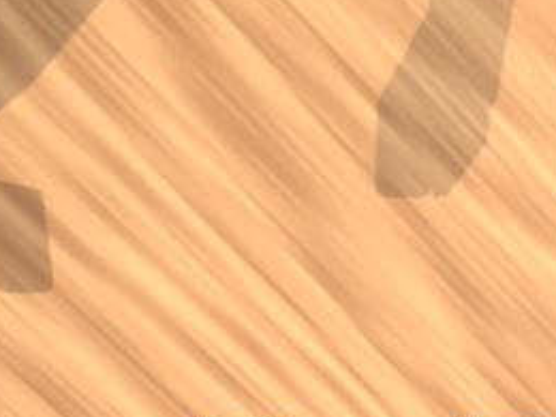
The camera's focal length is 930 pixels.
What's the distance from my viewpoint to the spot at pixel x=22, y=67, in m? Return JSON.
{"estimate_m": 0.165}
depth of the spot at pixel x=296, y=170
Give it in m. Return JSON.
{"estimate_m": 0.164}
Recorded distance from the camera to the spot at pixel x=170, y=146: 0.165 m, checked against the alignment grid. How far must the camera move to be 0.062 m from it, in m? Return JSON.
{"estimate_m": 0.103}
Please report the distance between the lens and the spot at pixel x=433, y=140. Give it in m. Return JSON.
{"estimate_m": 0.159}
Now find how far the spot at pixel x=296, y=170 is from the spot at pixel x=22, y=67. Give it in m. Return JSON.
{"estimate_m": 0.049}
